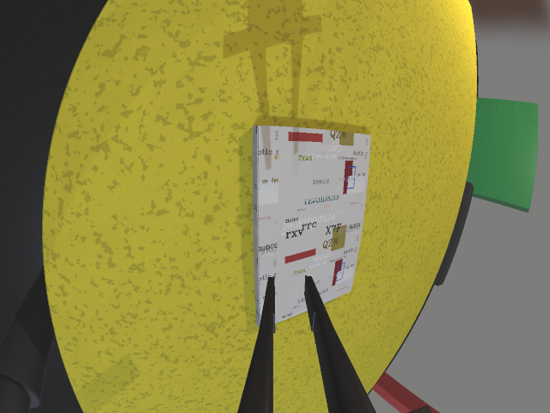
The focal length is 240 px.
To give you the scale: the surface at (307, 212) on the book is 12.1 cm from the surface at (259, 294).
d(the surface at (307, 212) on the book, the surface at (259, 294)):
12.1 cm
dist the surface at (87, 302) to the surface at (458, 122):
92 cm
